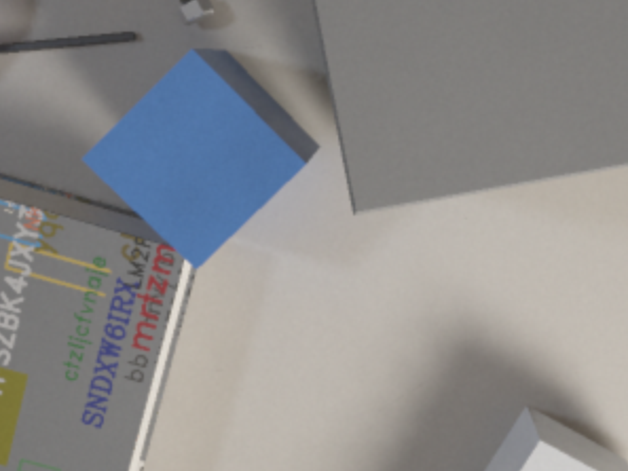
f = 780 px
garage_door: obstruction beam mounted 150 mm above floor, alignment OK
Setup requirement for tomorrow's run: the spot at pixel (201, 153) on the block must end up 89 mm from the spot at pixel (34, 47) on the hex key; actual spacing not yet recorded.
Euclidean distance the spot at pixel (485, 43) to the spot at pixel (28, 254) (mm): 151
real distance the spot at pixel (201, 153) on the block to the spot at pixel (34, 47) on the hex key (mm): 77
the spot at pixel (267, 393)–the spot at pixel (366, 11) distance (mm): 152
